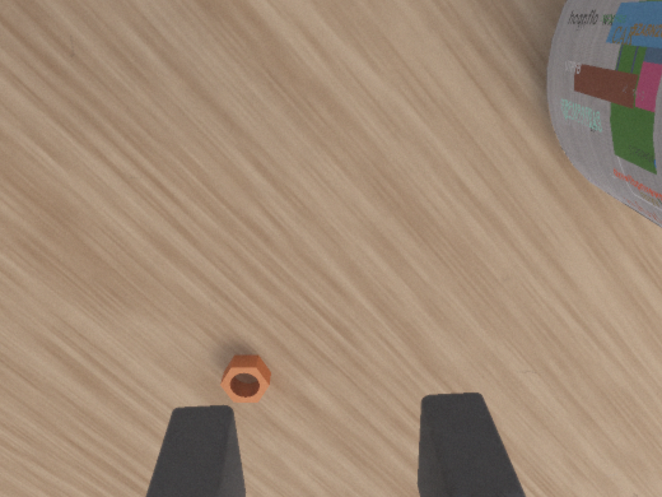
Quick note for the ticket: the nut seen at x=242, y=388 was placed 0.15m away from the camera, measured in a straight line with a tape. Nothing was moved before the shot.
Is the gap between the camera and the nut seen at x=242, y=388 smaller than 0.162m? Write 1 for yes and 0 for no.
1
